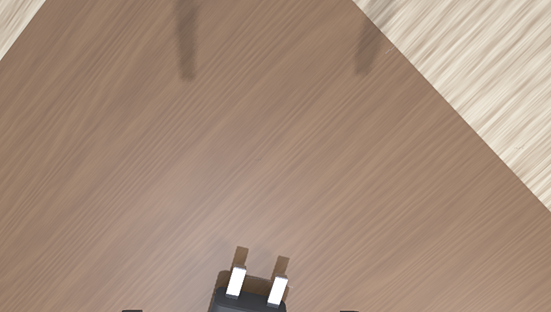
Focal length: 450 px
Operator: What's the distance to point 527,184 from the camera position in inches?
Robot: Somewhere near 9 inches.
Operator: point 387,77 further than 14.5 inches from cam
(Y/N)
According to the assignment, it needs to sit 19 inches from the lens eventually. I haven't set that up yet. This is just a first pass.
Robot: N.
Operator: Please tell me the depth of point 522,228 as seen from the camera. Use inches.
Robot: Estimated at 9.3 inches.
